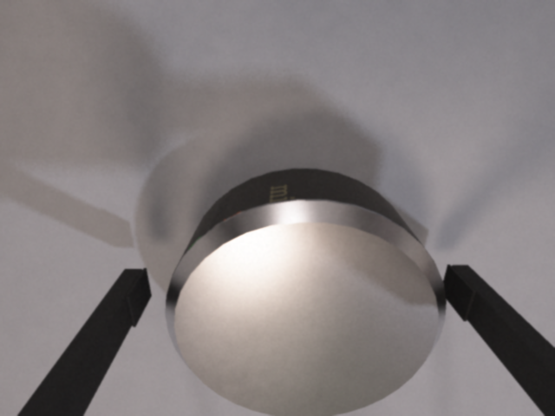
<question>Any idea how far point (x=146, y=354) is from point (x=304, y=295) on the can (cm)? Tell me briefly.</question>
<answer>Straight line: 10.2 centimeters.</answer>
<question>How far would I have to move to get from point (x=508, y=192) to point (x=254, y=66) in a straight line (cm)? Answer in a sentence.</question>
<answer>It's about 9.7 centimeters.</answer>
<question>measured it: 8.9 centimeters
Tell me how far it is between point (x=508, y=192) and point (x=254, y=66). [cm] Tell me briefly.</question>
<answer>Straight line: 8.9 centimeters.</answer>
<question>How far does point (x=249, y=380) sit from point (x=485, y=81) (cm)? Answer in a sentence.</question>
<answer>It comes to 10.9 centimeters.</answer>
